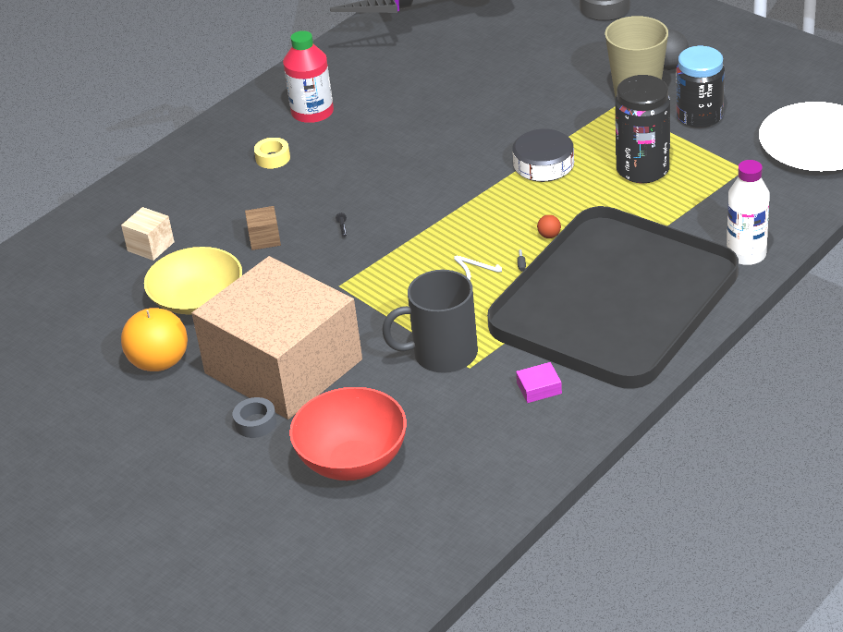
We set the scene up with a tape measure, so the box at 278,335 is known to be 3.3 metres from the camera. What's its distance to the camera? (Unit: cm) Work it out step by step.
Distance from the camera = 330.0 cm, as given
Answer: 330.0 cm
